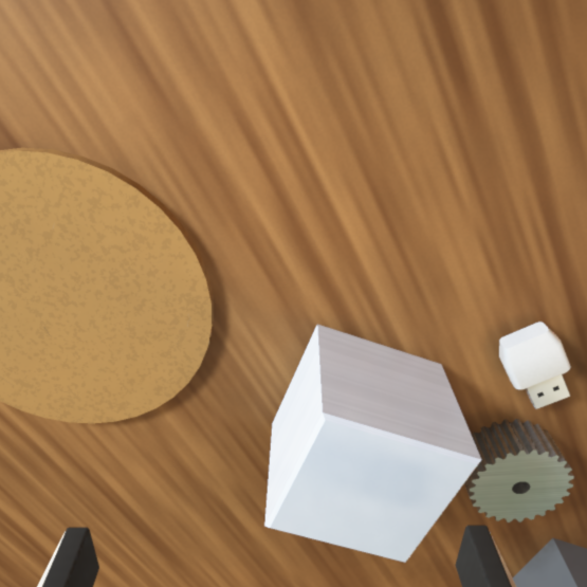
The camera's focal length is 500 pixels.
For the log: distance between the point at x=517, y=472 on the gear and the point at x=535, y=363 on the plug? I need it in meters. Looks like 0.041 metres.
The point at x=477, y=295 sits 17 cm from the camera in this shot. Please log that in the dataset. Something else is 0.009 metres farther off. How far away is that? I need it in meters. That would be 0.179 metres.
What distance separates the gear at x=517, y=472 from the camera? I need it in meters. 0.185 metres.
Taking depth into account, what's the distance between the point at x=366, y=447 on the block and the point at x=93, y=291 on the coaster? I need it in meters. 0.101 metres
